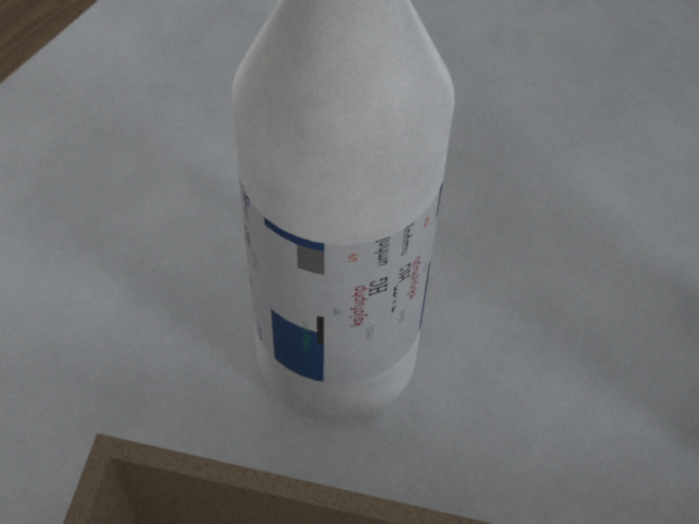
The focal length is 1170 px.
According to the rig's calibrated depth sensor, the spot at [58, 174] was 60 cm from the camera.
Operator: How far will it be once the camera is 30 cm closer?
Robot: 30 cm
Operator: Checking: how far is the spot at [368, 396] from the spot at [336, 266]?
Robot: 11.5 cm
